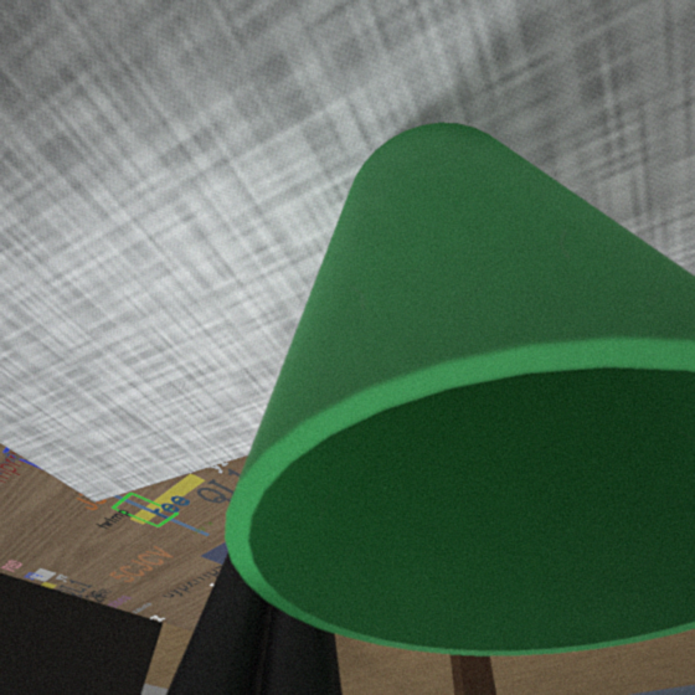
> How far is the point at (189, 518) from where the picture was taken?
27 cm
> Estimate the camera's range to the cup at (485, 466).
10.7 cm
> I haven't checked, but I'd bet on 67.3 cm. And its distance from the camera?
10.7 cm
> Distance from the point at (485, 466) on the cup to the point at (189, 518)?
22 cm
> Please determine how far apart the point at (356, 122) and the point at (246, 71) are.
3.1 cm
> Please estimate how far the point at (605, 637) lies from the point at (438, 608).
2.9 cm
